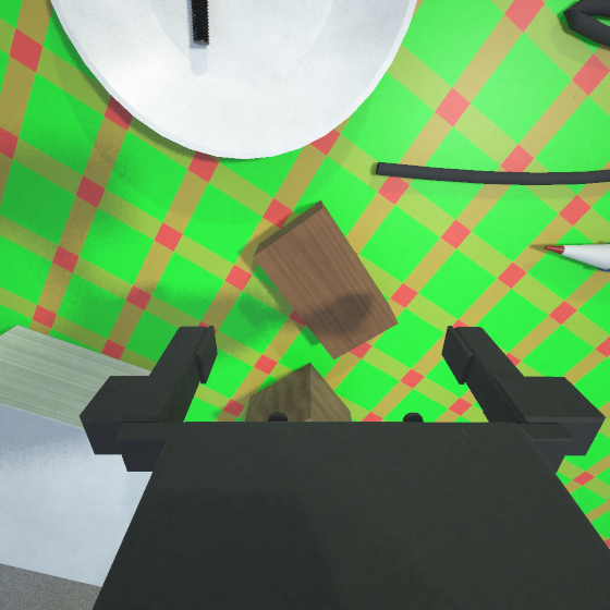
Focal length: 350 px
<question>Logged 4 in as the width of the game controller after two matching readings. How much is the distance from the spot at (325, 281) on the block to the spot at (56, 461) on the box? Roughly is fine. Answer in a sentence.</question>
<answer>I'd say 8 in.</answer>
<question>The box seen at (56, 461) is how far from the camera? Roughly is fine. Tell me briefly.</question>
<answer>Somewhere near 8 in.</answer>
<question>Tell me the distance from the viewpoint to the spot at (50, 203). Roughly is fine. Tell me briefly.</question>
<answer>Somewhere near 8 in.</answer>
